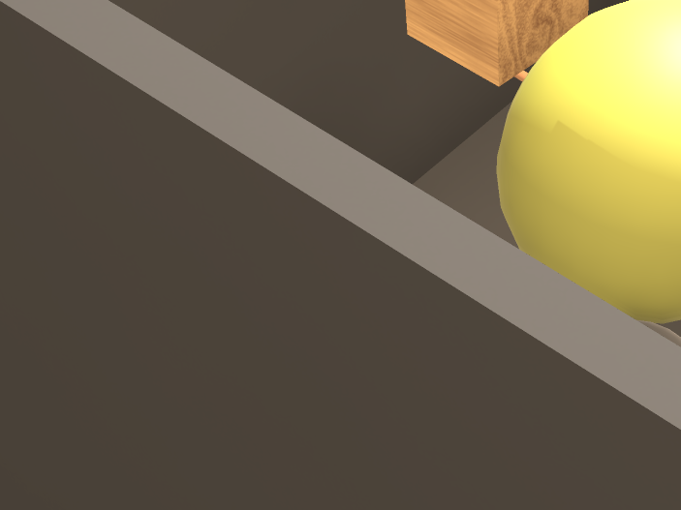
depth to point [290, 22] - 0.444 meters.
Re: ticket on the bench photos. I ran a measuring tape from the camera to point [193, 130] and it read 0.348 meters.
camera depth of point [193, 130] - 0.348 meters.
